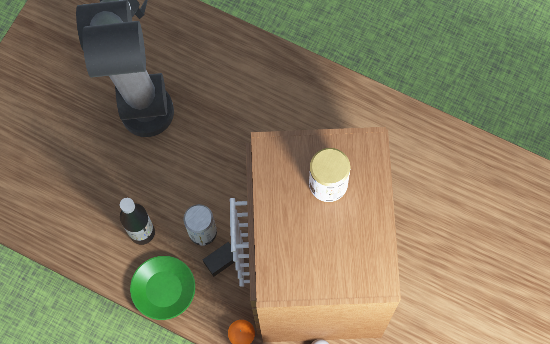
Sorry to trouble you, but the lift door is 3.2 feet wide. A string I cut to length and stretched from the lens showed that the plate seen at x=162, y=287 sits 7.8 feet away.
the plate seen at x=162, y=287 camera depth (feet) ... 7.8
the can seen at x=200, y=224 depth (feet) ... 7.5
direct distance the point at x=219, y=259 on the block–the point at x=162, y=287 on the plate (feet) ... 0.5
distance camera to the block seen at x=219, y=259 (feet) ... 7.8
